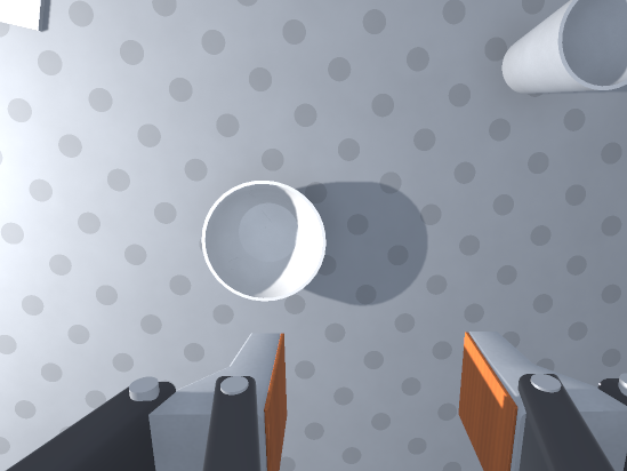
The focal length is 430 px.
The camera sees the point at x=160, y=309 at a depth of 45 cm.
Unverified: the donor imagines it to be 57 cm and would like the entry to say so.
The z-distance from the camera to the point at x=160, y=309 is 45 cm.
